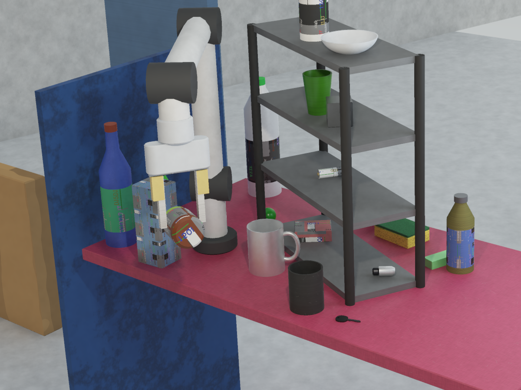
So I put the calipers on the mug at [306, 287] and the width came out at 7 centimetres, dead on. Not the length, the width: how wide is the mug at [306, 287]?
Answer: 7 centimetres
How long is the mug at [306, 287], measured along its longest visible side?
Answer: 12 centimetres
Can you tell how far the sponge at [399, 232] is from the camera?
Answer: 288 centimetres
